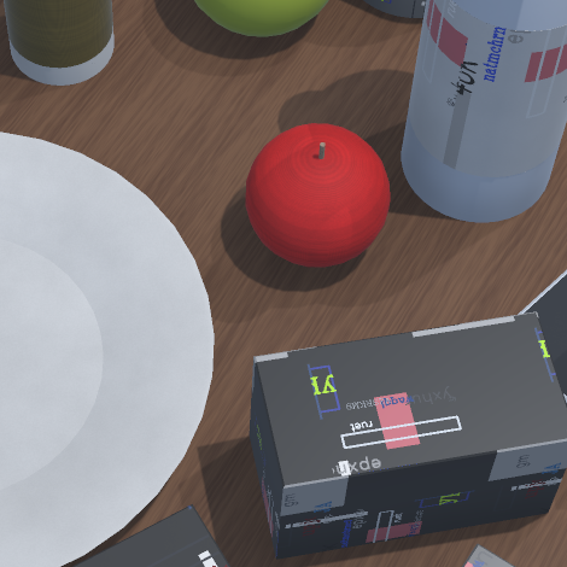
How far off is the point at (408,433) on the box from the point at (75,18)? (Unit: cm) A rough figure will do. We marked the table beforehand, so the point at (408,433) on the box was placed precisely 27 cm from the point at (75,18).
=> 27 cm.
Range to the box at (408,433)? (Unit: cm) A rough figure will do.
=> About 71 cm.
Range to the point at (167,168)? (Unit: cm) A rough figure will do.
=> About 86 cm.
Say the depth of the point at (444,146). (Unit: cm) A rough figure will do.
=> About 81 cm.
